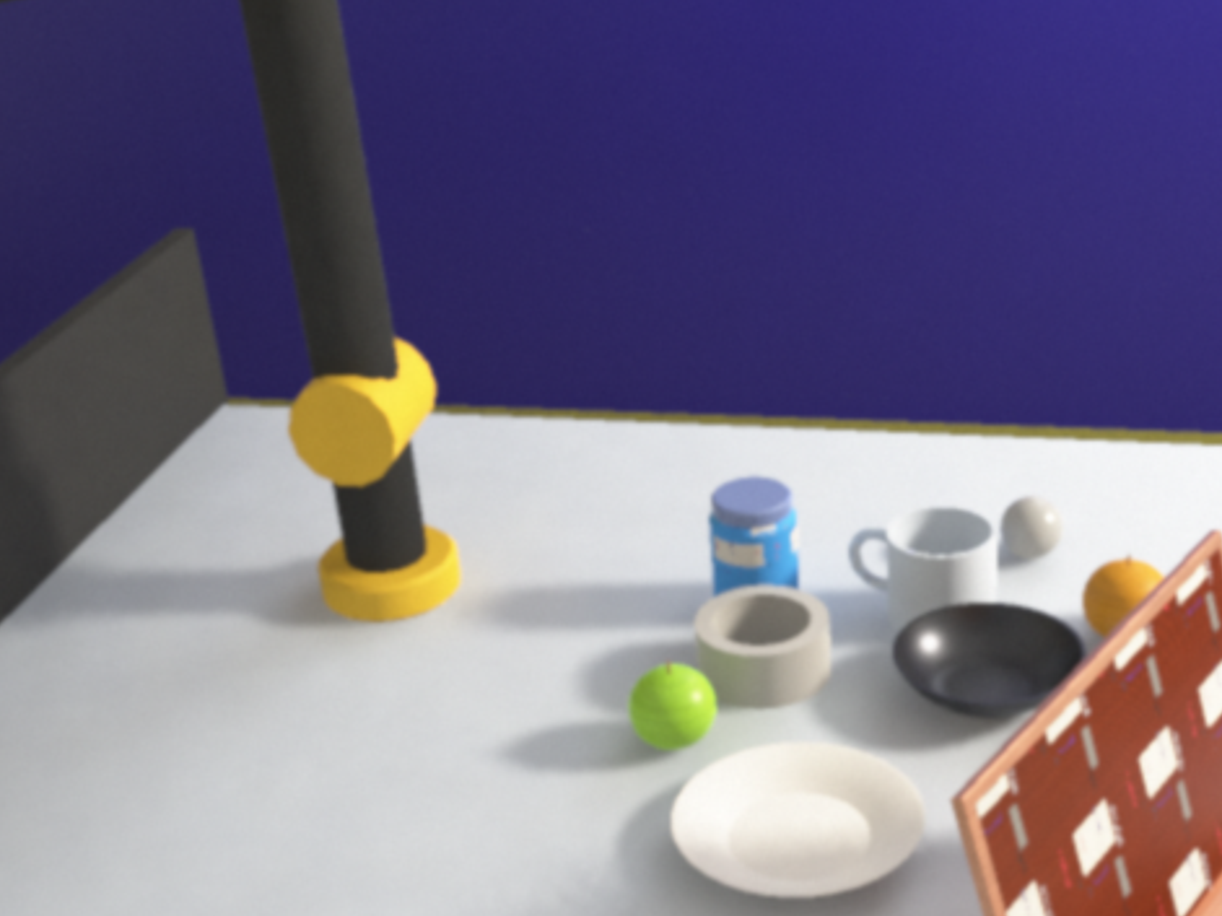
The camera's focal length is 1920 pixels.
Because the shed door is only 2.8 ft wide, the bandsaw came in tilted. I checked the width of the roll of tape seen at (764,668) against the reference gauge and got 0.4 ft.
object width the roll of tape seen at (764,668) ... 0.4 ft
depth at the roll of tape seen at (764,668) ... 5.8 ft
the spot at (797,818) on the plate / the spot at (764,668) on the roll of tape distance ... 0.6 ft
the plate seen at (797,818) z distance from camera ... 5.3 ft
